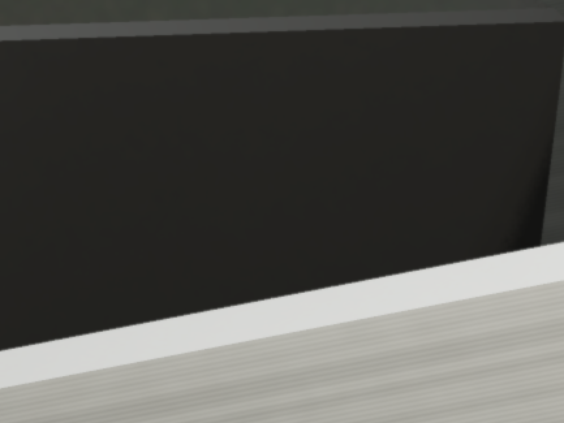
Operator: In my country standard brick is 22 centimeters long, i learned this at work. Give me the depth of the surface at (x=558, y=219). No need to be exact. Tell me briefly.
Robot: Estimated at 90 centimeters.
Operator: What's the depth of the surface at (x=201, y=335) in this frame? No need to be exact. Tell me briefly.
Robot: Somewhere near 60 centimeters.
